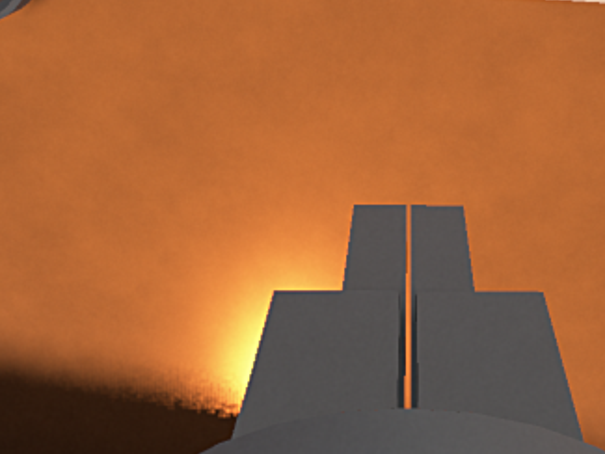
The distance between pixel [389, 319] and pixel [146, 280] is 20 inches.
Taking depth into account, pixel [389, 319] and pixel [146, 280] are 20 inches apart.
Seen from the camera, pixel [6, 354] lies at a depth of 27 inches.
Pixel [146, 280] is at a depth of 24 inches.
